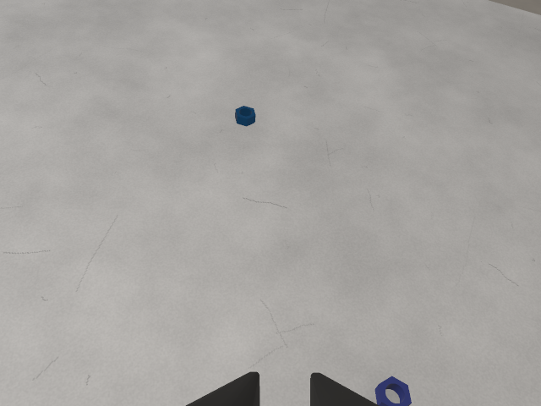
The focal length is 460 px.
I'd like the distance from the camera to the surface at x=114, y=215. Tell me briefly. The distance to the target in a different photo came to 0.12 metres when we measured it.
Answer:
It's roughly 0.188 metres from the lens.
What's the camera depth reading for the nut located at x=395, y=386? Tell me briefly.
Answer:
Roughly 0.15 metres from the viewpoint.
